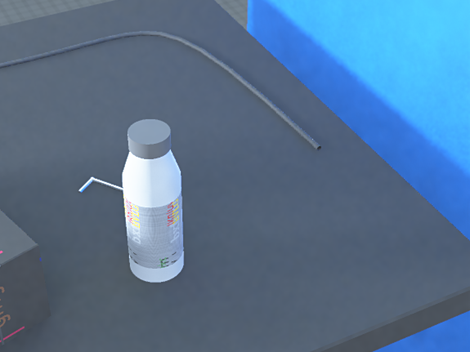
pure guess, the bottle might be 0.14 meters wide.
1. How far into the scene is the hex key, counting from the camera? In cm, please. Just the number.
76.1
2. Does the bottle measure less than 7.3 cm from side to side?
yep
